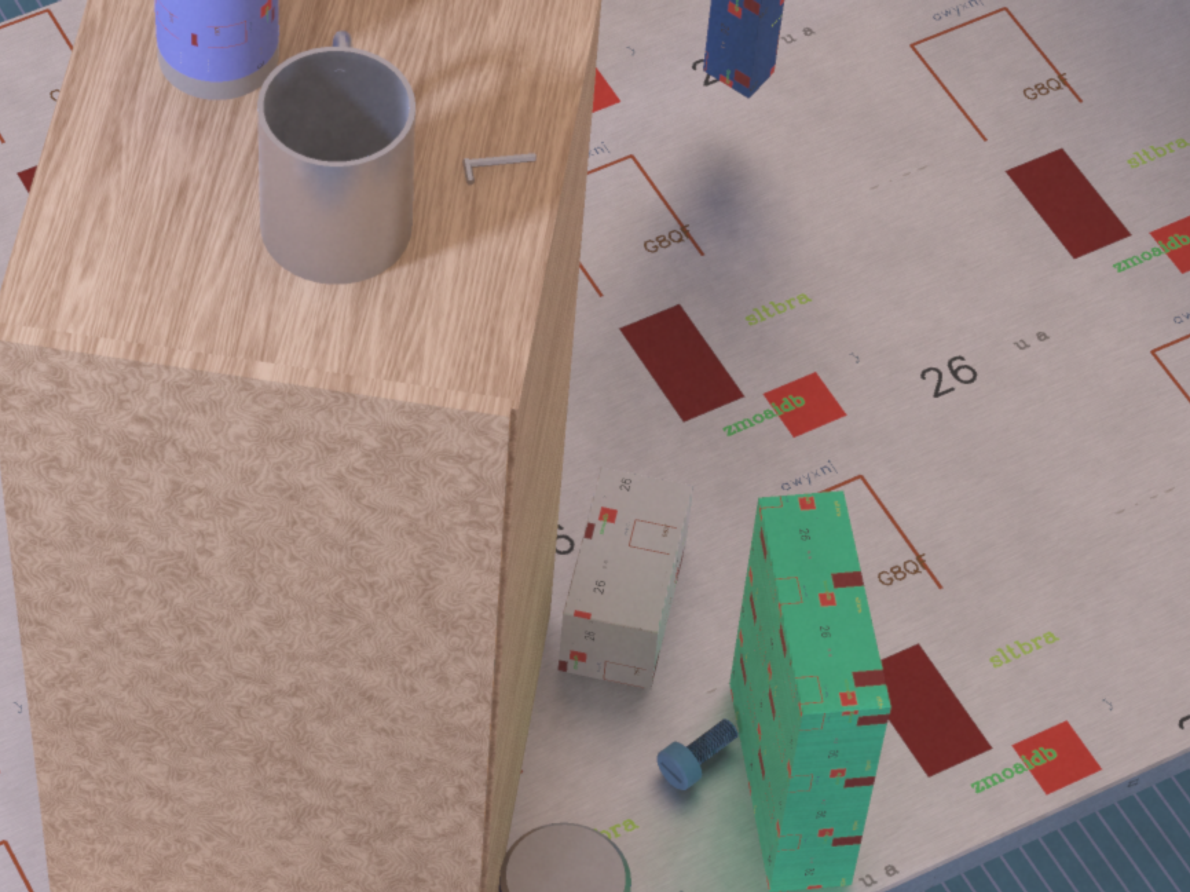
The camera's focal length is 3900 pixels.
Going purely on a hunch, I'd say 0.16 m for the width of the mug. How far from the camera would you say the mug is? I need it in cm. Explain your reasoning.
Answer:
True size ≈ 7.8 cm
Endpoints: (259, 157), (413, 157)
Size in the image = 413 − 259 = 154 px
Distance from the camera = focal length × true size ÷ size in the image = 3900 × 7.8 ÷ 154 = 197.5 cm
